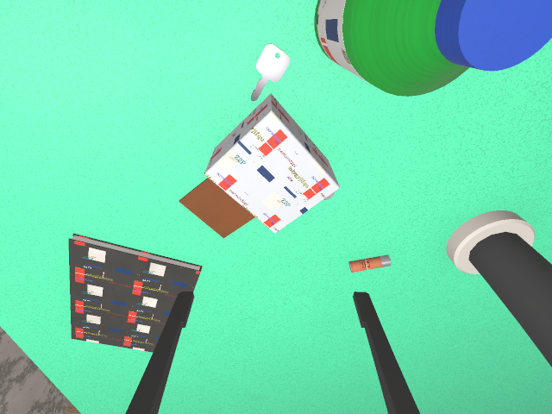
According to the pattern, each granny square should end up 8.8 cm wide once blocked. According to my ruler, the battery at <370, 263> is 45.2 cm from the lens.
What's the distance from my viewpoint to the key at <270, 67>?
29 cm

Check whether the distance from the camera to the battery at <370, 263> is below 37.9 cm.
No

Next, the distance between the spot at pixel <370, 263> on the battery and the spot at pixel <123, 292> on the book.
44.1 cm

